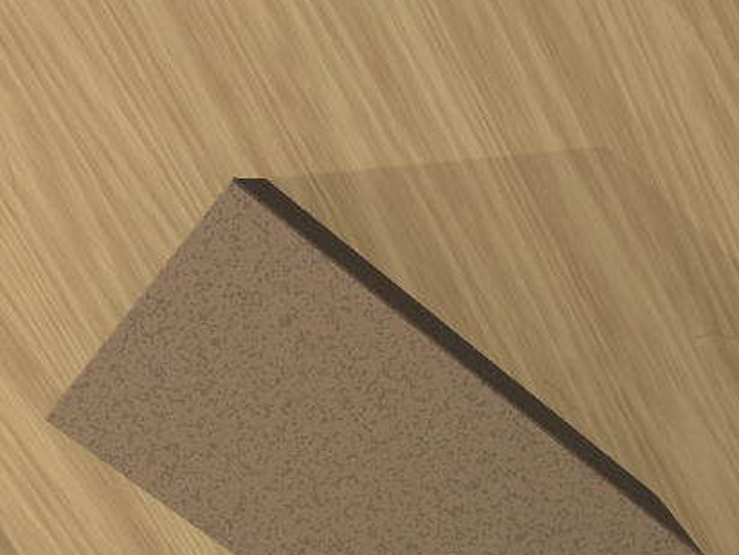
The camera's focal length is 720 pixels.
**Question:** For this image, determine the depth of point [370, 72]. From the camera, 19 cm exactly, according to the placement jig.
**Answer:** 19 cm

